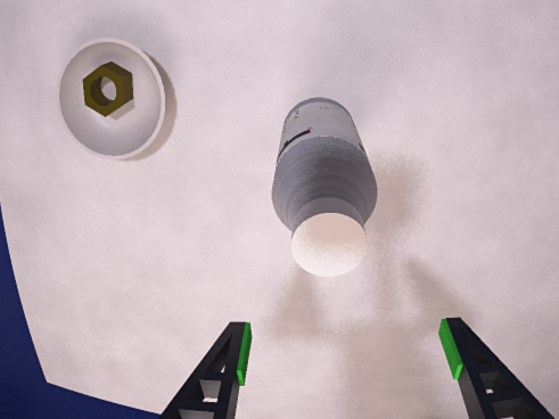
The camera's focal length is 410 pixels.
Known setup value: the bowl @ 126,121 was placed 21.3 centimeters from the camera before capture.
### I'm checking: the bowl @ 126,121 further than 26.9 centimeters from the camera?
No.

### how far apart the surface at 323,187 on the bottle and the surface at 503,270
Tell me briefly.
Straight line: 19 centimeters.

